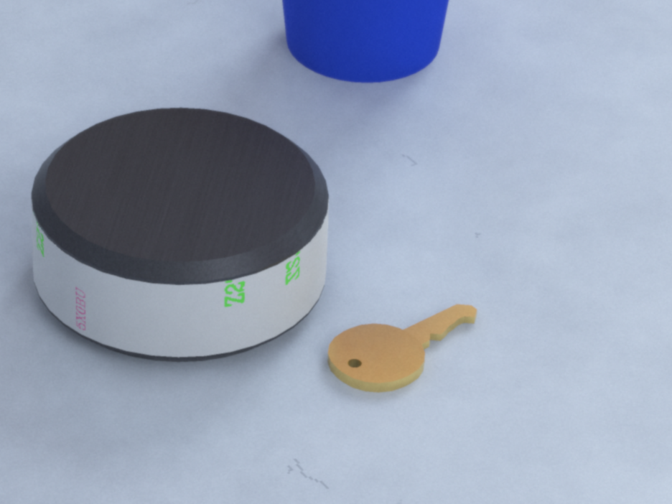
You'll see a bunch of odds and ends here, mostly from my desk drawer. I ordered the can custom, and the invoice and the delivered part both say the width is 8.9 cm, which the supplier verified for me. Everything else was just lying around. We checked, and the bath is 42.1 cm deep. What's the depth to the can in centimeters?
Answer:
99.6 cm
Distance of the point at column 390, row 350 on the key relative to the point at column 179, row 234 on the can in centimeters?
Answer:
7.3 cm
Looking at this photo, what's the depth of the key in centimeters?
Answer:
100.6 cm
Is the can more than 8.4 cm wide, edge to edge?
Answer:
yes
